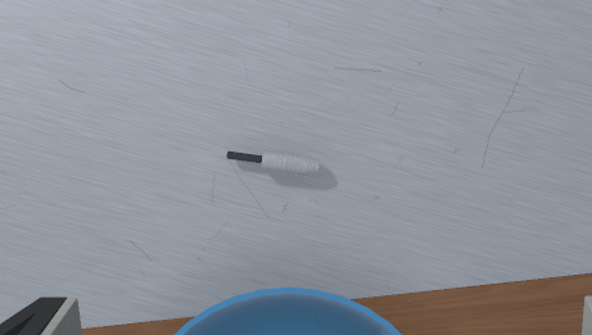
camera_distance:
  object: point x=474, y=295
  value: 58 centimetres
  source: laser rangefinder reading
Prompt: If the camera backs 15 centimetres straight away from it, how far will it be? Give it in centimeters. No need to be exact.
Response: 73

